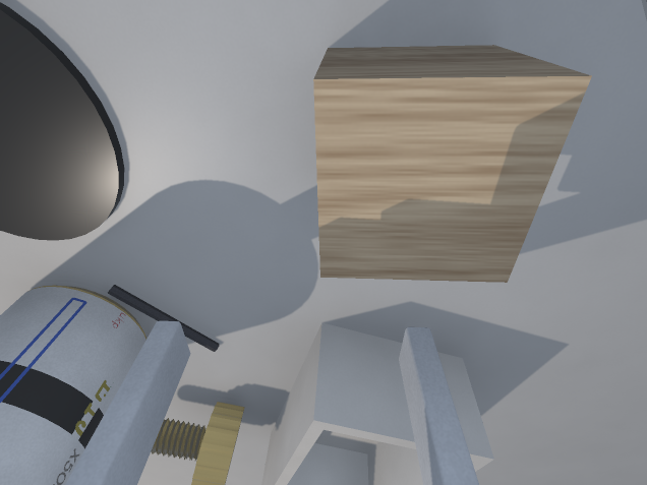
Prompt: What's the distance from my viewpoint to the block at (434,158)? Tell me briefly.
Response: Roughly 67mm.

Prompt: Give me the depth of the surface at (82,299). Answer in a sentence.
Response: It's 157mm away.

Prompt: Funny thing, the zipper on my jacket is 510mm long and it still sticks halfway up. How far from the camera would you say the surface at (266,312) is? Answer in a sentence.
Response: It's 167mm away.

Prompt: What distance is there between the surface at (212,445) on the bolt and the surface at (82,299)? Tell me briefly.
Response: Estimated: 105mm.

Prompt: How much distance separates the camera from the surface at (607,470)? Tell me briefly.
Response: About 244mm from the camera.

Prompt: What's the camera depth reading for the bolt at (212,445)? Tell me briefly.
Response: Roughly 186mm from the viewpoint.

